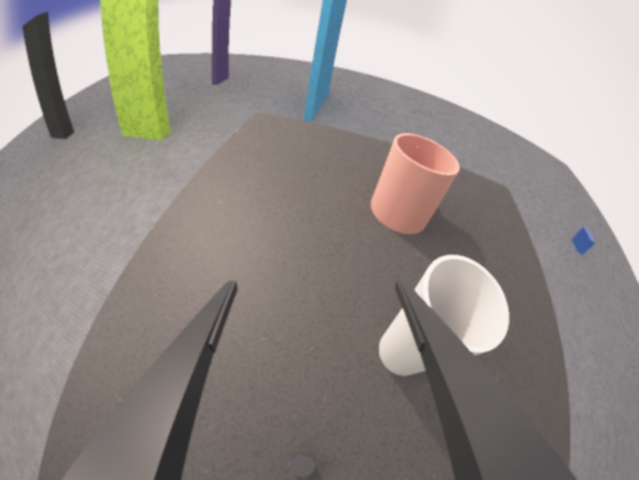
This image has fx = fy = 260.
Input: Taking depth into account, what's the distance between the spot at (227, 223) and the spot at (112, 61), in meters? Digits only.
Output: 2.05
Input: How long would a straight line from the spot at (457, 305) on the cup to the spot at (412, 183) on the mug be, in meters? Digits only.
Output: 0.15
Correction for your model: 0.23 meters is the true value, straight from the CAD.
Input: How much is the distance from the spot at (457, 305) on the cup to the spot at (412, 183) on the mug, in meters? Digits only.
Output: 0.23
